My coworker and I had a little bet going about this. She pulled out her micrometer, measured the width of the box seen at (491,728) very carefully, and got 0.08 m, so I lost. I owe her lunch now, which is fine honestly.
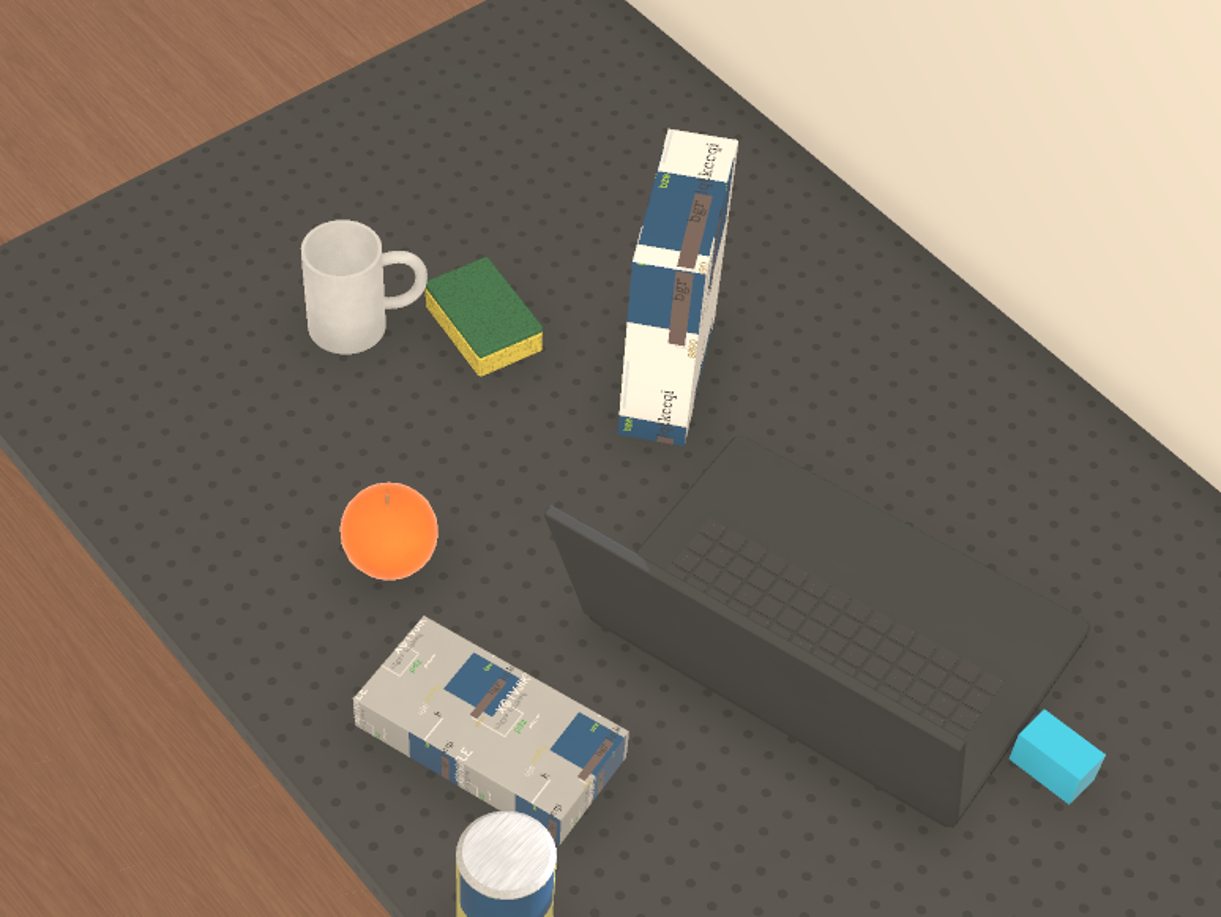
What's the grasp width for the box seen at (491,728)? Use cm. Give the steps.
Physical span = 8.0 cm (as stated)
So the width is 8.0 cm.
